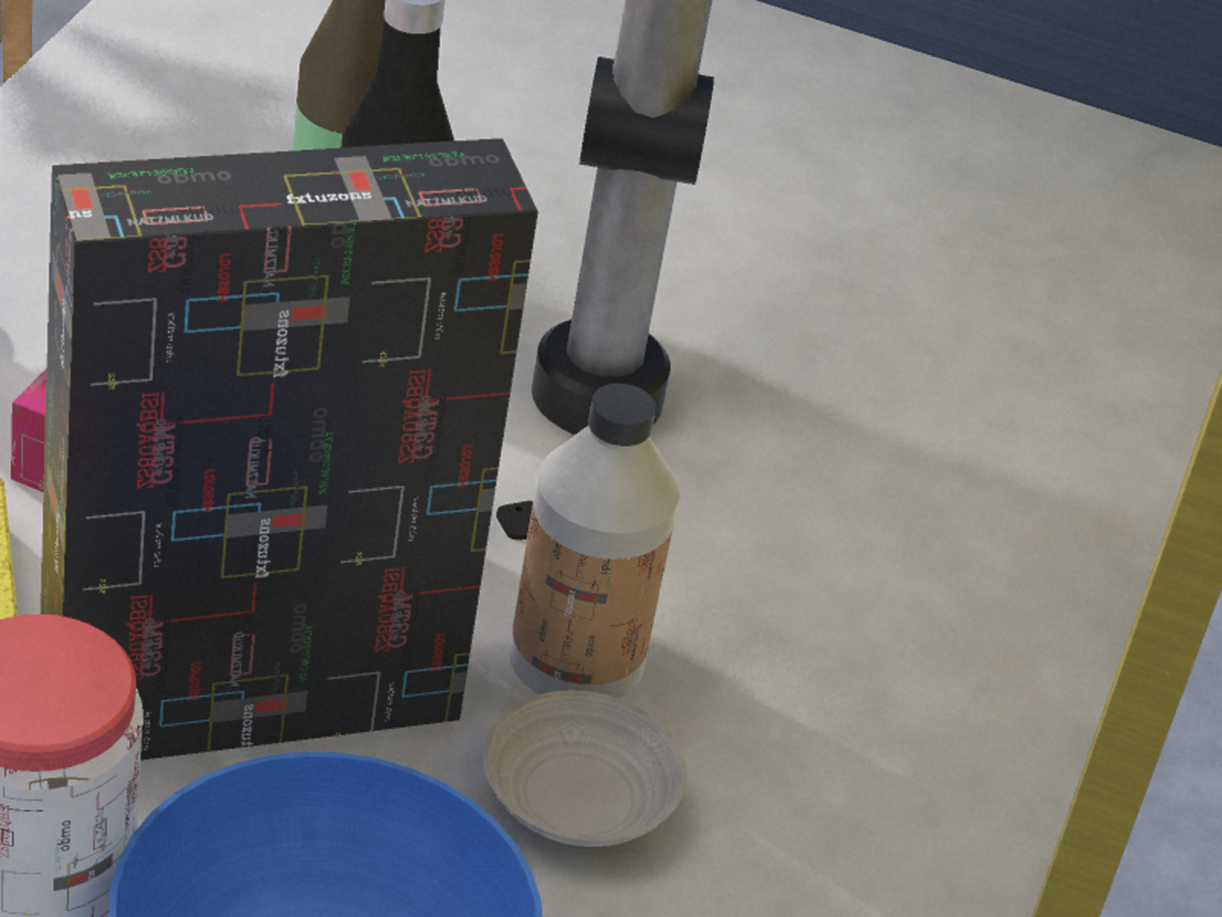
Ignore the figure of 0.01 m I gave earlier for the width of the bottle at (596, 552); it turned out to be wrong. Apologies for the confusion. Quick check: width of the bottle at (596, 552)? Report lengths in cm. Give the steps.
Depth: about 140.3 cm
Endpoints: (528, 529), (666, 553)
Apparent span = sqrt((666 - 528)^2 + (553 - 529)^2) = 140 px
Focal length: about 2960 px
Actual span = depth * apparent span / focal length = 140.3 * 140 / 2960 = 6.6 cm
